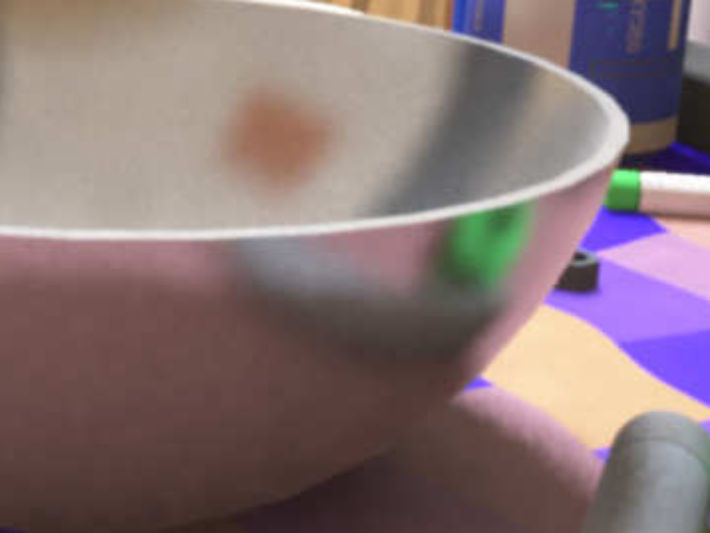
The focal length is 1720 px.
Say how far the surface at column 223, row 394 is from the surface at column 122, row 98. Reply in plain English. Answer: Straight line: 16.3 cm.
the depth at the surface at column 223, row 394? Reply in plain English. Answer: 23.1 cm or so.
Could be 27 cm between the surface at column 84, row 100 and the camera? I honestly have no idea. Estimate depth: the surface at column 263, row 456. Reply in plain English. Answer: It's roughly 24.7 cm from the lens.
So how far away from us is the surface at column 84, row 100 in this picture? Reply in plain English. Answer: 38 cm, roughly.
